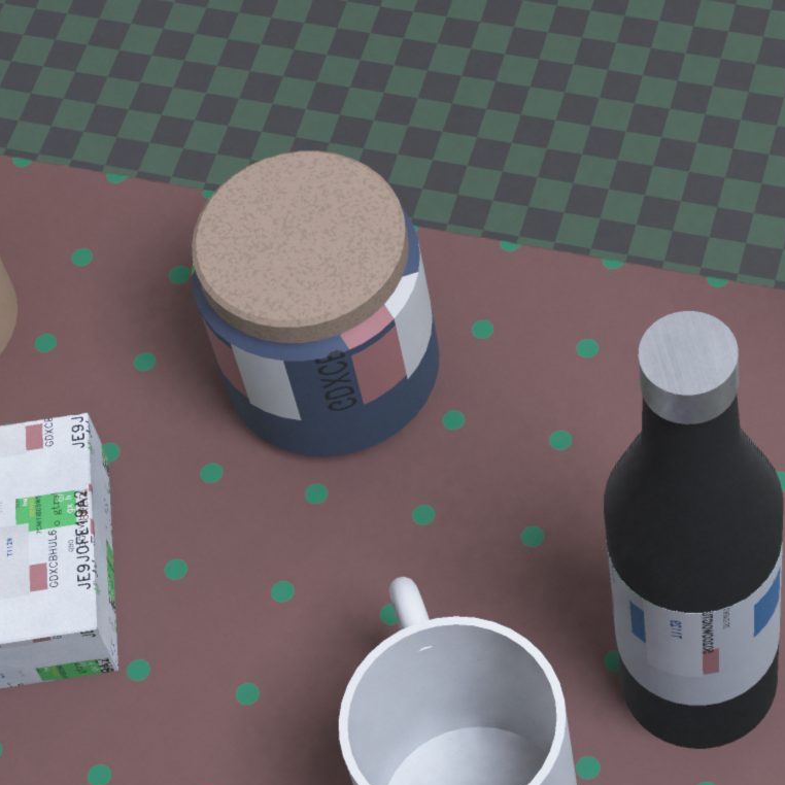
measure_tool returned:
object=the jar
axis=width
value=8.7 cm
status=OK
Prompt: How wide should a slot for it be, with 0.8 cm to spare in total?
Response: Going by the figure you gave, it's 9.5 cm.

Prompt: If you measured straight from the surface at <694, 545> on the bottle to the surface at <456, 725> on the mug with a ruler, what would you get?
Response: It comes to 17.3 cm.

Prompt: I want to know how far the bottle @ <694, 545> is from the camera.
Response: The depth is 78.3 cm.

